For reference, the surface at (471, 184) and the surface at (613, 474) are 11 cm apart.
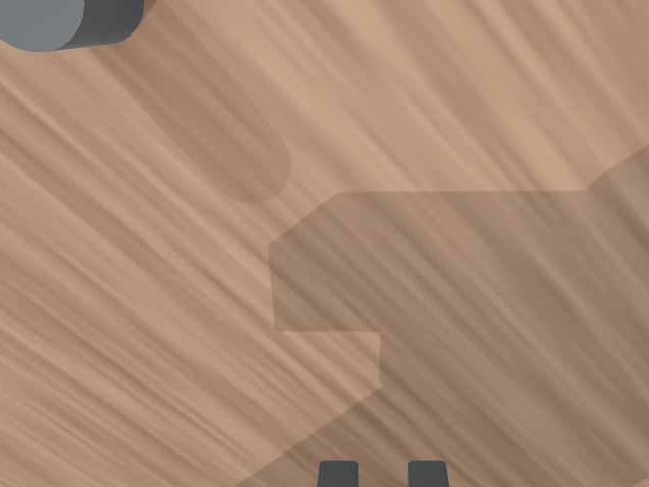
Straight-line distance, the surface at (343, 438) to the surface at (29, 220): 11 cm.
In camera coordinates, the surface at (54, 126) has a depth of 13 cm.
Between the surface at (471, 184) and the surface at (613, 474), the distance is 11 cm.
